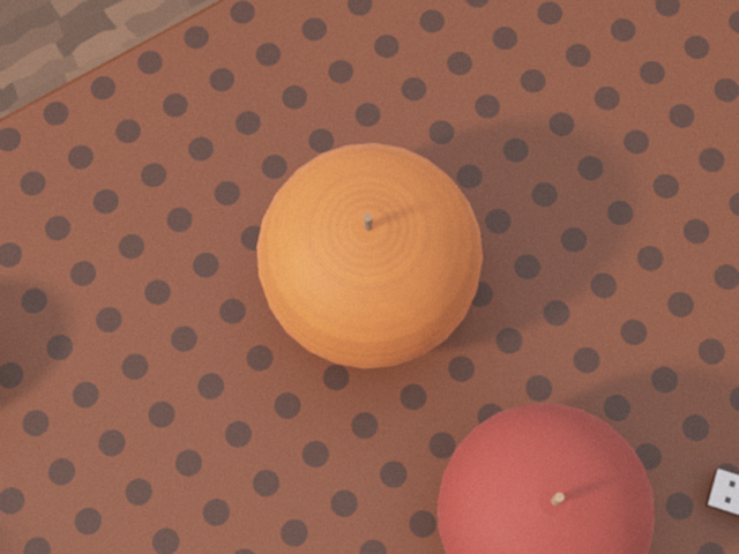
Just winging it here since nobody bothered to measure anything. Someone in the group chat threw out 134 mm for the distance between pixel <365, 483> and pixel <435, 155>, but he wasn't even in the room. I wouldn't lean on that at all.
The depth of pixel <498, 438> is 431 mm.
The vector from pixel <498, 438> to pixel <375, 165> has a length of 88 mm.
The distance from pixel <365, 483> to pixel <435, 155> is 113 mm.
